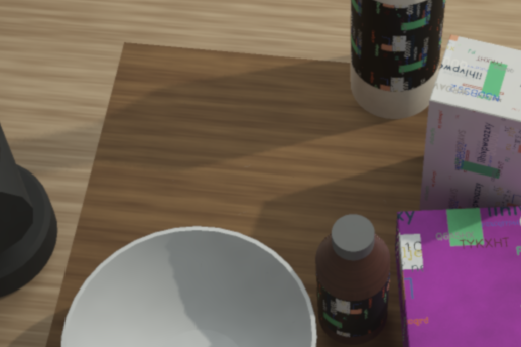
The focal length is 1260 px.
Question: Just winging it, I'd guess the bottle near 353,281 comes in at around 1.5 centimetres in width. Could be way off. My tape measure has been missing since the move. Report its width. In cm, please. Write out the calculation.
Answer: Depth ≈ 90.6 cm
Endpoints: (316, 279), (388, 279)
Size in pixels = 388 - 316 = 72 px
Real size = depth · size in pixels / focal length = 90.6 · 72 / 1260 = 5.2 cm
